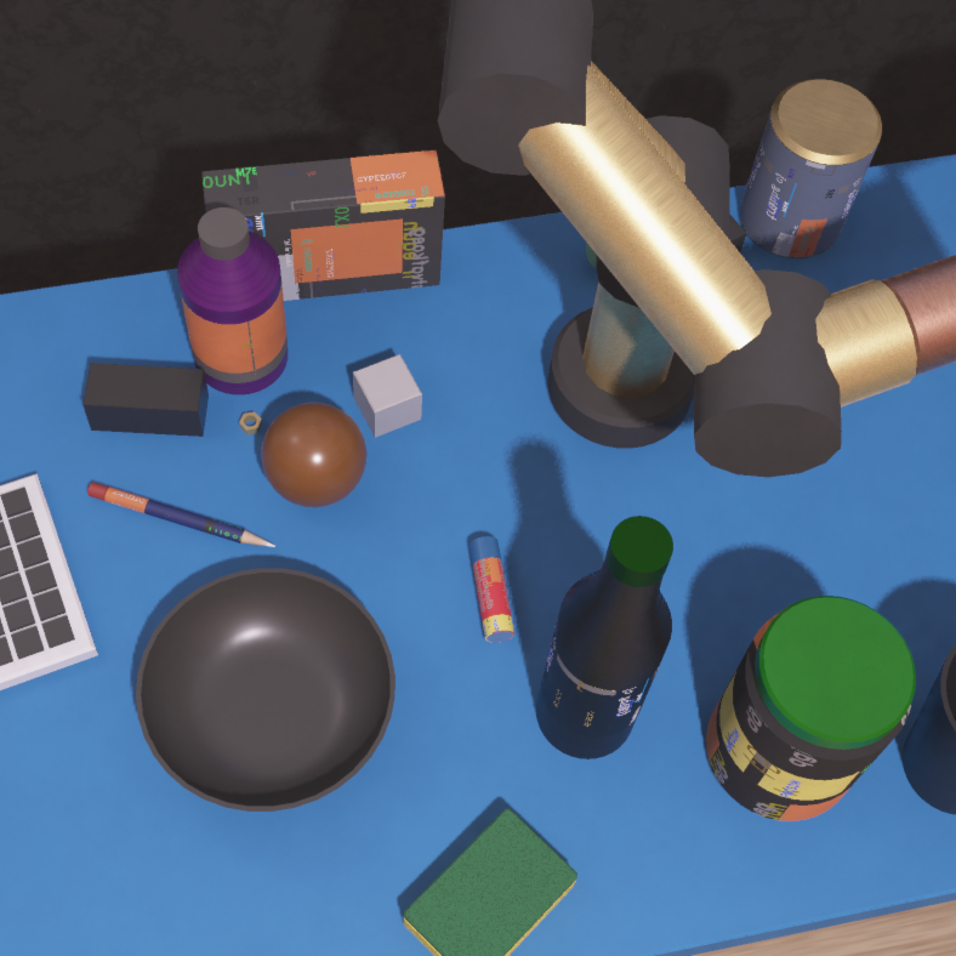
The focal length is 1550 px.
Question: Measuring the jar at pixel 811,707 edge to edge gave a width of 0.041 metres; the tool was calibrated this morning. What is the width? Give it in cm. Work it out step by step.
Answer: True span = 4.1 cm (your figure)
No estimate is needed, so the answer is 4.1 cm.
